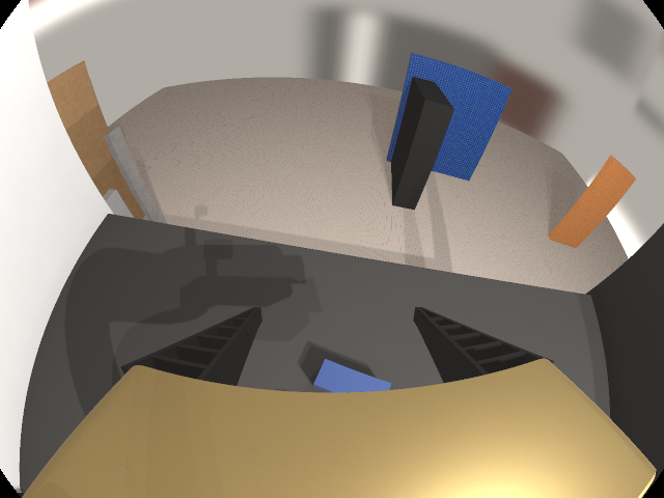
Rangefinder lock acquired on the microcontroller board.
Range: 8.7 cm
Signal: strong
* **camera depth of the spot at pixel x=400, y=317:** 31.6 cm
